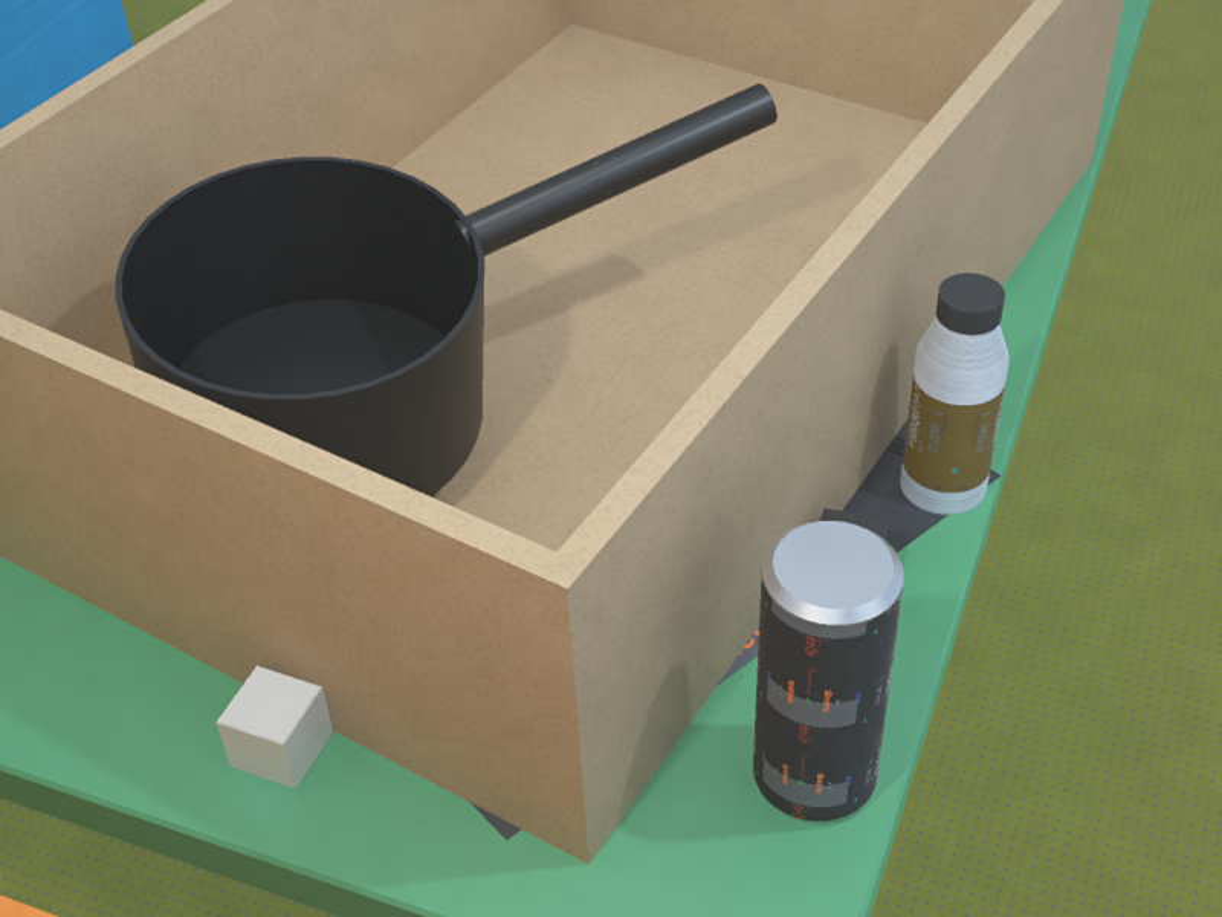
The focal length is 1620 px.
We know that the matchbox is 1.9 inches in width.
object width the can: 2 inches
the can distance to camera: 24 inches
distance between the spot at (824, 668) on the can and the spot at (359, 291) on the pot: 14.9 inches
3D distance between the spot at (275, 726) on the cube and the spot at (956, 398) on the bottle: 13.5 inches
